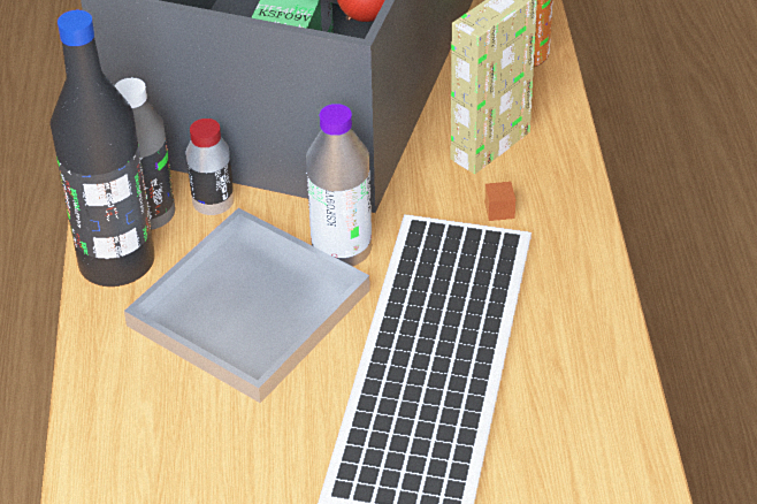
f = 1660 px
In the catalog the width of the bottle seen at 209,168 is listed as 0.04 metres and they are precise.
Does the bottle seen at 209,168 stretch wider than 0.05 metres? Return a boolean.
false
